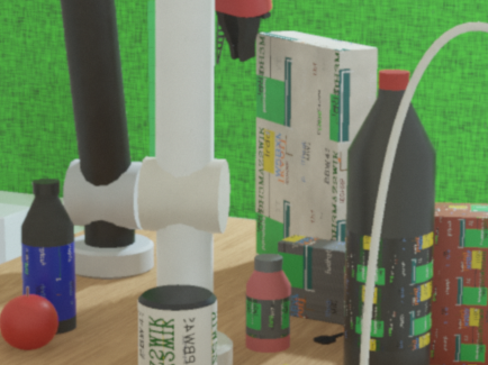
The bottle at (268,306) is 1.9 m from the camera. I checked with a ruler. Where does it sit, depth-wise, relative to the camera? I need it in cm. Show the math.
Depth = 190.0 cm (given)
There's nothing to calculate: the depth is 190.0 cm.
